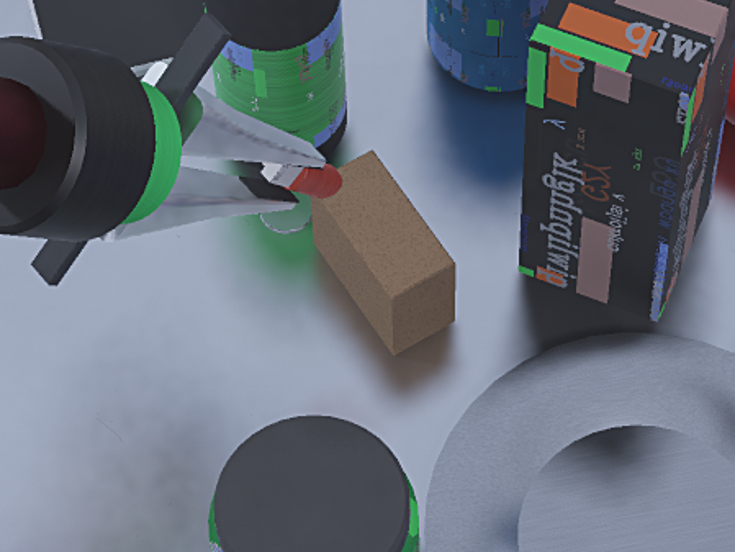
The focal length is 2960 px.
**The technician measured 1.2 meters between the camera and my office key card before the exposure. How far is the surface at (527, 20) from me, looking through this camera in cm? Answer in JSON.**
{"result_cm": 139}

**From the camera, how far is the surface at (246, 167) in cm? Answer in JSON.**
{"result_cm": 143}

